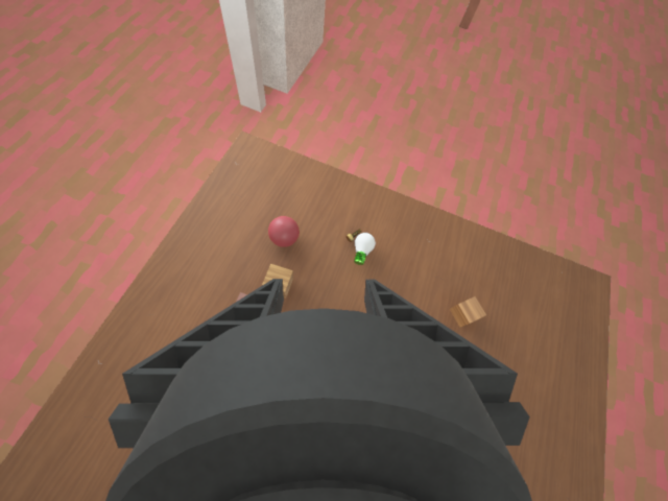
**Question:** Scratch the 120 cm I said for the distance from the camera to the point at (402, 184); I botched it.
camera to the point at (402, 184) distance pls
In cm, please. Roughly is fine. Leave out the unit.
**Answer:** 153

